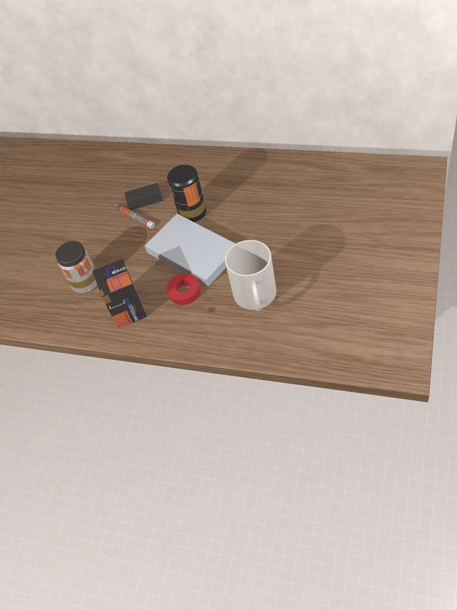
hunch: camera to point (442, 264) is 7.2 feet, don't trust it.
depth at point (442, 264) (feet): 7.7
